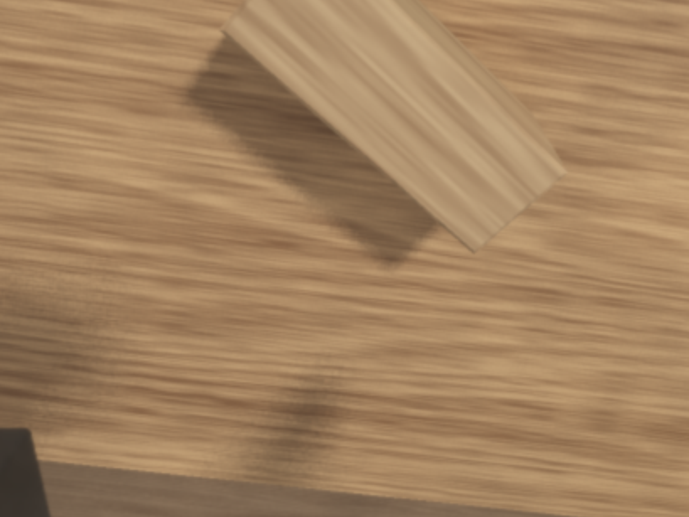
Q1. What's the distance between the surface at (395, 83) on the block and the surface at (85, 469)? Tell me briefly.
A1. ~141.8 centimeters

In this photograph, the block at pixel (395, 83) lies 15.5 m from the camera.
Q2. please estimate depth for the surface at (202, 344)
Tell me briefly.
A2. Depth: 24.9 centimeters.

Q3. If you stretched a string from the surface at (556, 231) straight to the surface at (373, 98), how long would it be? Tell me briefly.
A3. Straight line: 9.2 centimeters.

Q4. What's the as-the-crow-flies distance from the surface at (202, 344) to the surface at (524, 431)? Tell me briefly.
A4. ~11.8 centimeters

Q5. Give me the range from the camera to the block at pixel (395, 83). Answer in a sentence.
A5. Roughly 15.5 centimeters. The 15.5 m figure must have the wrong number or unit.

